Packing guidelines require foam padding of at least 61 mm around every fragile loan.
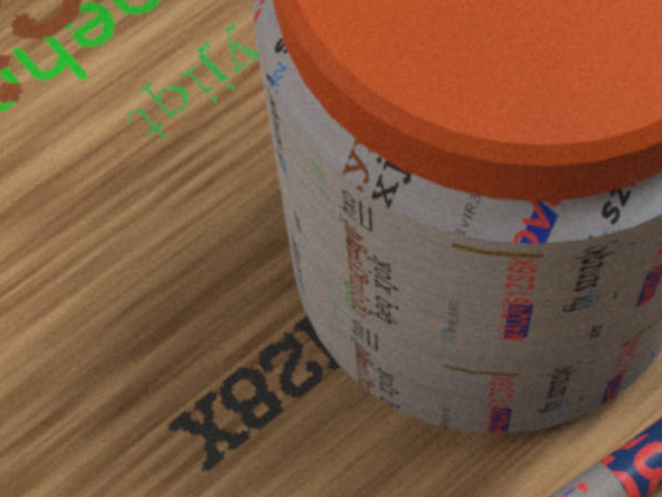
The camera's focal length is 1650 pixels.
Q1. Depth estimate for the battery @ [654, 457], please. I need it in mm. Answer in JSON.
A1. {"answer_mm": 301}

